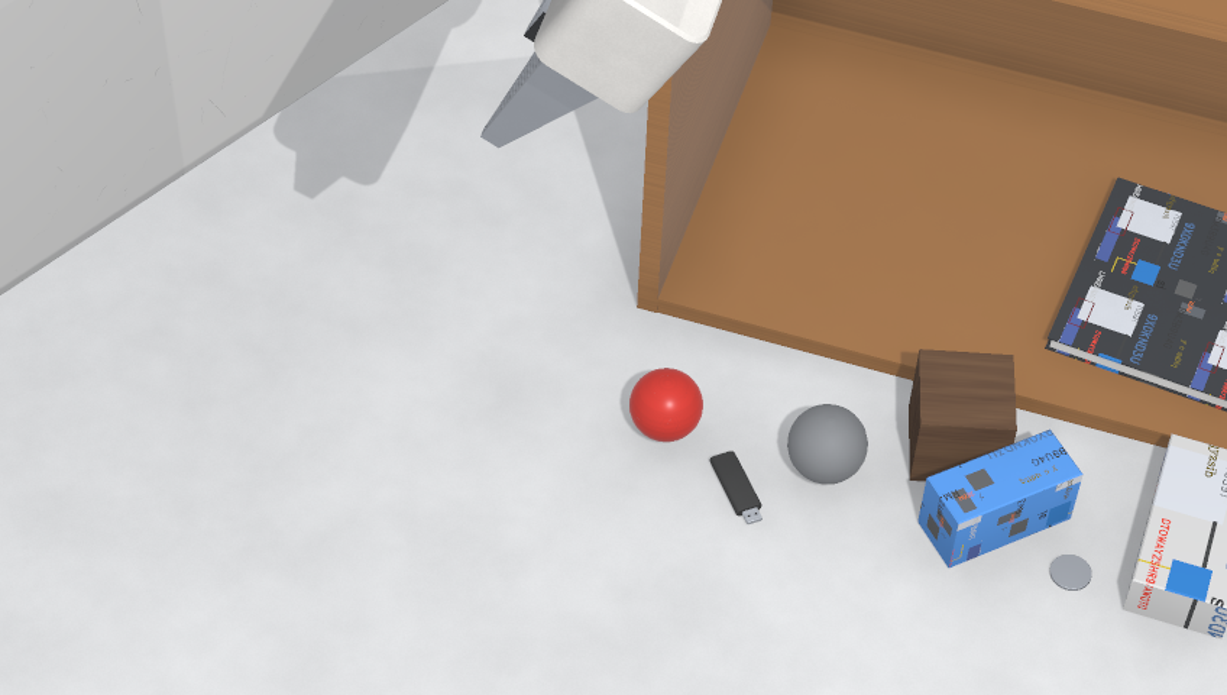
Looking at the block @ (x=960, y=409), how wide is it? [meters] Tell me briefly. Maybe 0.05 metres.
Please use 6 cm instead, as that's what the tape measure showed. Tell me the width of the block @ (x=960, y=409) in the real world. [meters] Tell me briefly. 0.06 metres wide.
